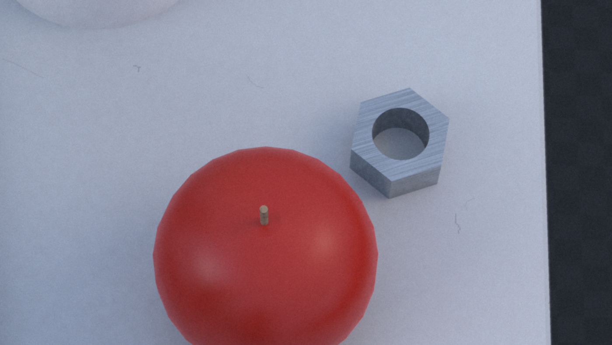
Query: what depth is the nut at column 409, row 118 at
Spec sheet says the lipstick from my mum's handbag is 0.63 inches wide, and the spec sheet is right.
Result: approximately 21.8 inches
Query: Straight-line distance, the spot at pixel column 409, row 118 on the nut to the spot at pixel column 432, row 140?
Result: approximately 0.6 inches
